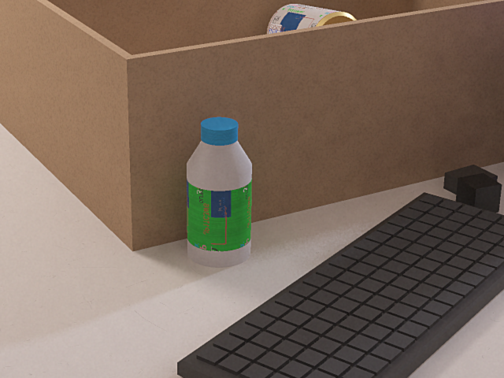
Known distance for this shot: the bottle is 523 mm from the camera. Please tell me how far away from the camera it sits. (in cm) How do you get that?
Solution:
Distance ~ 52.3 cm (from the question)
So the depth is 52.3 cm.
